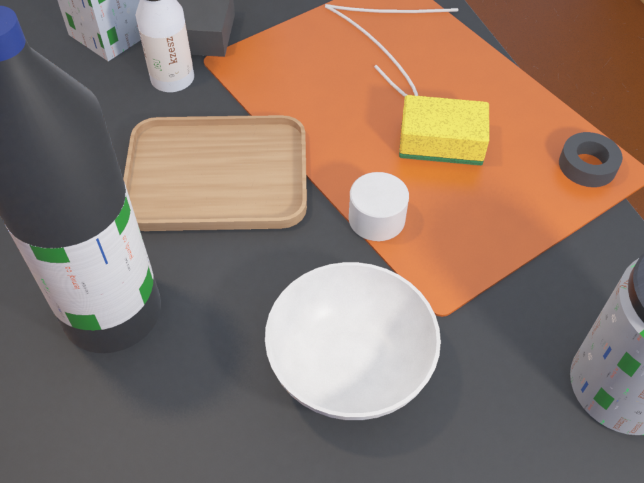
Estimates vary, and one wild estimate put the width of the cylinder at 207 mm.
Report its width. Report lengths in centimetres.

5.2

